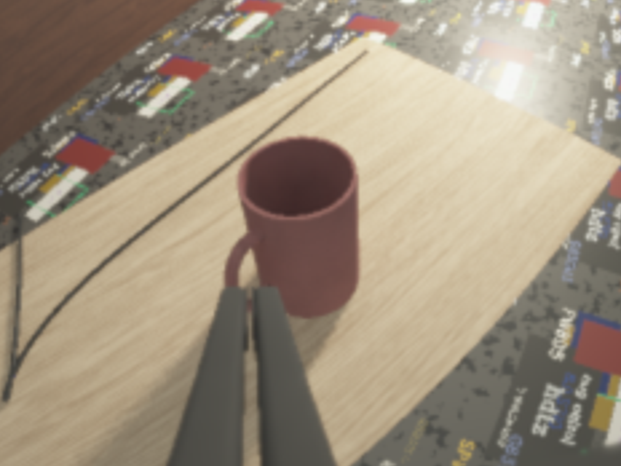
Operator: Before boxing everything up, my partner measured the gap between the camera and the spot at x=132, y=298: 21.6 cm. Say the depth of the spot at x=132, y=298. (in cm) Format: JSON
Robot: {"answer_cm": 21.6}
